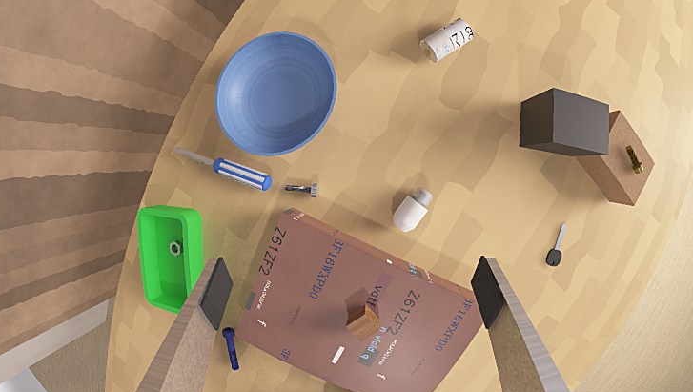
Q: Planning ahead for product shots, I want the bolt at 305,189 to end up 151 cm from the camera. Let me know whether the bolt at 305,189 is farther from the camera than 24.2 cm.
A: yes
